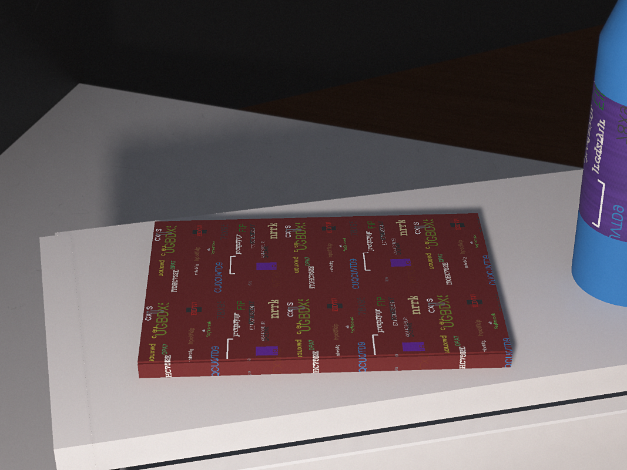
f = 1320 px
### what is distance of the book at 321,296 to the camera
680 millimetres

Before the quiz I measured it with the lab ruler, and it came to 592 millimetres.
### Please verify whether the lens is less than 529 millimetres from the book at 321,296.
no

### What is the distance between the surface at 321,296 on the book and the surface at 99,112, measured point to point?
738 millimetres

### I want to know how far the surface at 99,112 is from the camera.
1284 millimetres

